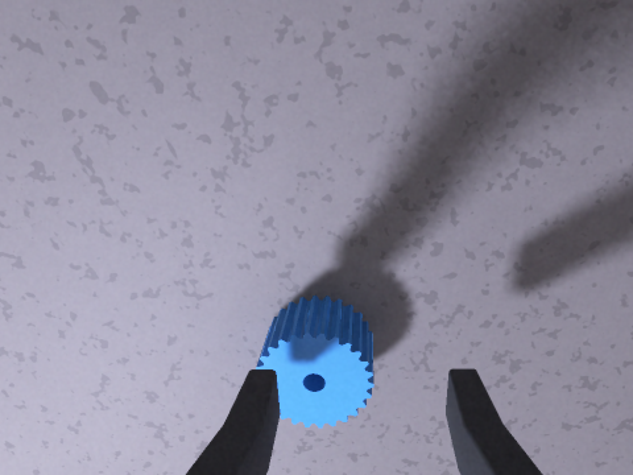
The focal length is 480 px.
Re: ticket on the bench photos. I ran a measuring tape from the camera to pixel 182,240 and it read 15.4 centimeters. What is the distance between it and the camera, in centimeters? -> 15.4 centimeters
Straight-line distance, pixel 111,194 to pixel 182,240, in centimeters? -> ~2.5 centimeters
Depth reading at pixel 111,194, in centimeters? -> ~15 centimeters
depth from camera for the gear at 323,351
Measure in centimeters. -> ~14 centimeters
